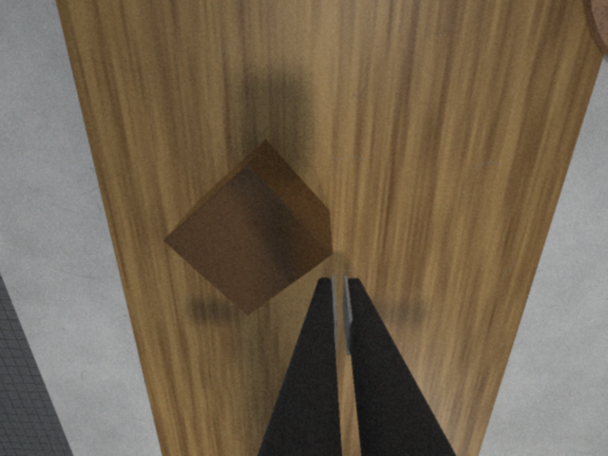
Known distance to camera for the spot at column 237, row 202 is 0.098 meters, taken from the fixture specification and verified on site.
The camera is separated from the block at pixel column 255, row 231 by 0.101 meters.
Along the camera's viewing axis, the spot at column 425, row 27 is 0.109 meters out.
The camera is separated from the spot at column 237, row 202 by 0.098 meters.
